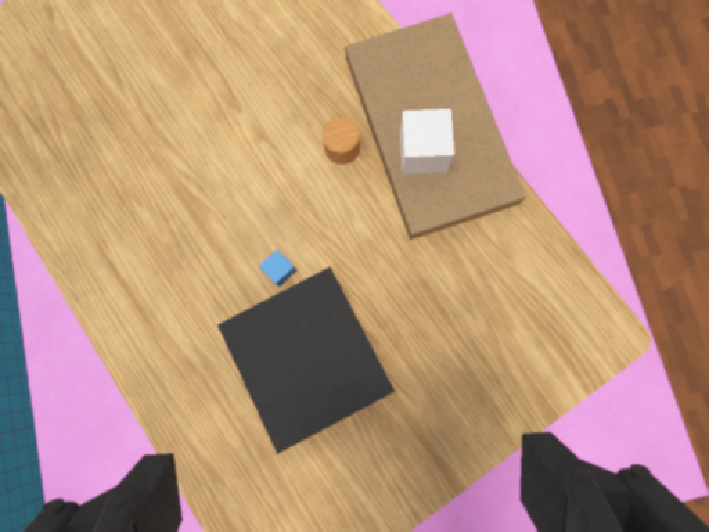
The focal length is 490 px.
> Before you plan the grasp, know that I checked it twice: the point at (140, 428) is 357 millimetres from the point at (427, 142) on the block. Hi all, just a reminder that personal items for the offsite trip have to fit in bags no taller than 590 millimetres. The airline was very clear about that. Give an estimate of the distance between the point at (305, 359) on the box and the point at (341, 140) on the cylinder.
199 millimetres
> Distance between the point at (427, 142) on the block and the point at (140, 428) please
357 millimetres
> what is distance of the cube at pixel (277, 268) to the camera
437 millimetres
